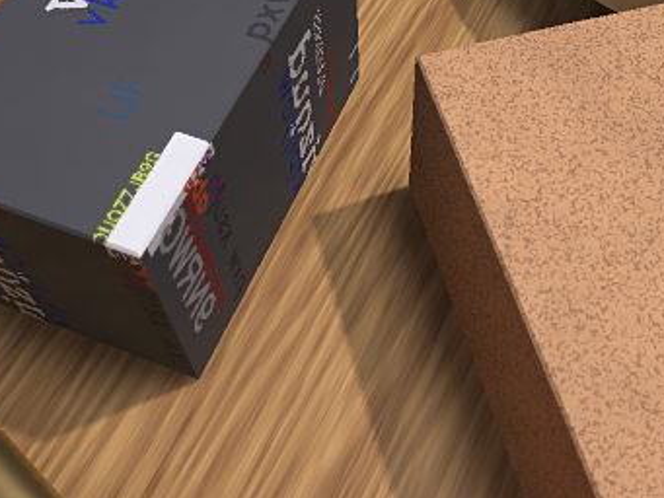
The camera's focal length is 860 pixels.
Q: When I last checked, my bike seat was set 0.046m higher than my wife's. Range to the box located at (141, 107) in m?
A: 0.207m
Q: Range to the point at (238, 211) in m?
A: 0.233m
